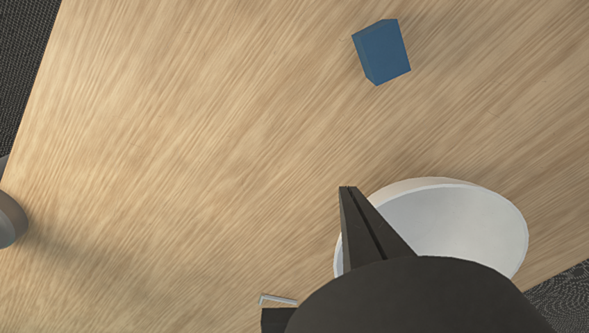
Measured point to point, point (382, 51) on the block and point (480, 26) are 0.094 meters apart.
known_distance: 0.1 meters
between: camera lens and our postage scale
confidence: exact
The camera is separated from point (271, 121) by 0.254 meters.
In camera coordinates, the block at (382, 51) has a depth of 0.188 meters.
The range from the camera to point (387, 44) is 0.186 meters.
